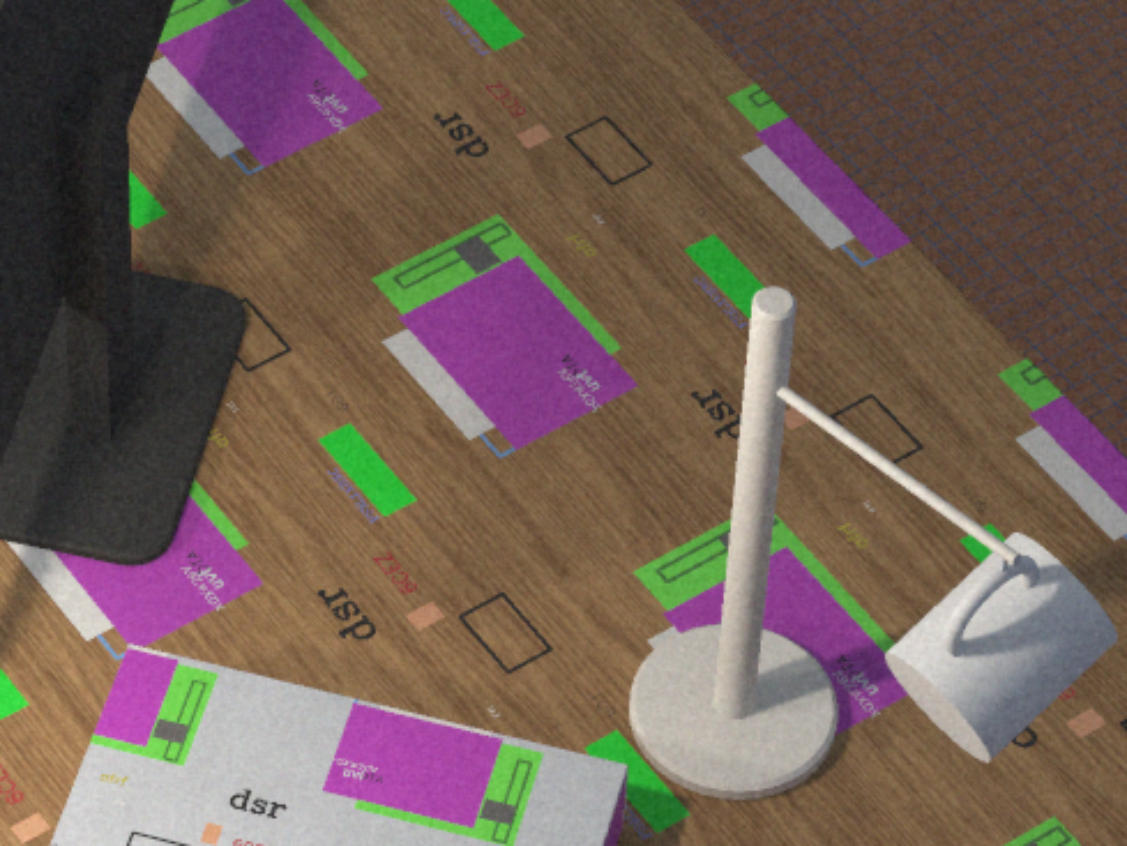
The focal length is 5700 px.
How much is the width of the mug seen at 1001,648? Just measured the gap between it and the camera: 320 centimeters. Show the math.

Depth ~ 320.0 cm (from the question)
Opposite edges: (930, 714), (1075, 576)
Size in pixels = sqrt((1075 - 930)**2 + (714 - 576)**2) = 200 px
Physical size = depth * size in pixels / focal length = 320.0 * 200 / 5700 = 11.2 cm
